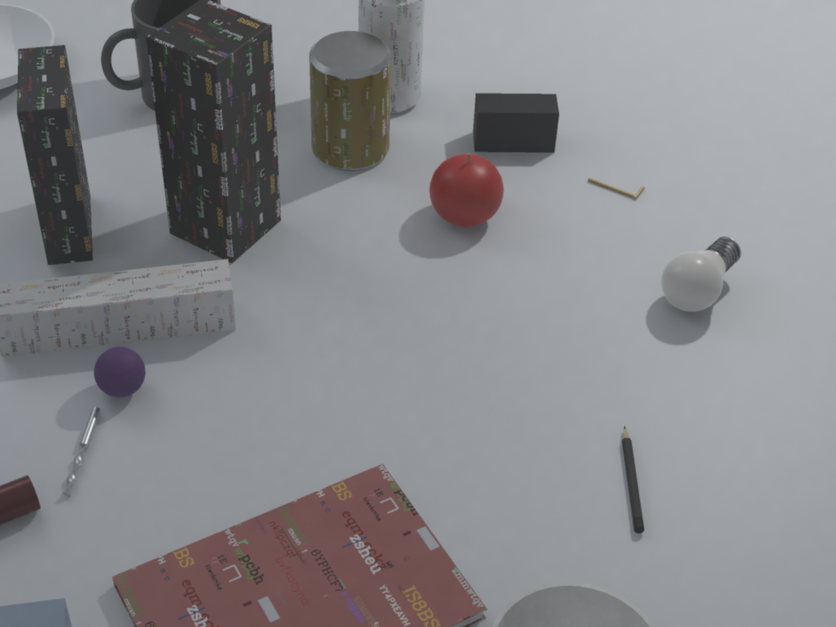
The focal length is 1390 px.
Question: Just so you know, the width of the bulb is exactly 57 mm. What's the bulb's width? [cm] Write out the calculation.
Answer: Actual span ≈ 5.7 cm (your figure)
There's nothing to calculate: the width is 5.7 cm.
